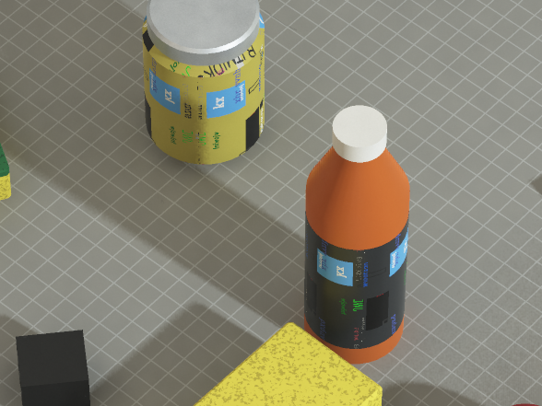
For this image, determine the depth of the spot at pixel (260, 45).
228 cm
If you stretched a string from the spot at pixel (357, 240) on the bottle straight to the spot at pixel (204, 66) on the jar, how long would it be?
17 cm
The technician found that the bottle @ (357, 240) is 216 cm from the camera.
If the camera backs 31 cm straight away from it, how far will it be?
247 cm
